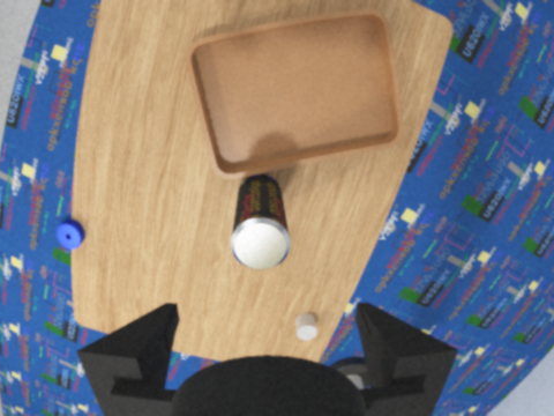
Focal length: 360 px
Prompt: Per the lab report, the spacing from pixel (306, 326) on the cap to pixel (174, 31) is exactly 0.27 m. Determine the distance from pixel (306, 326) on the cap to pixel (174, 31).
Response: 0.27 m.

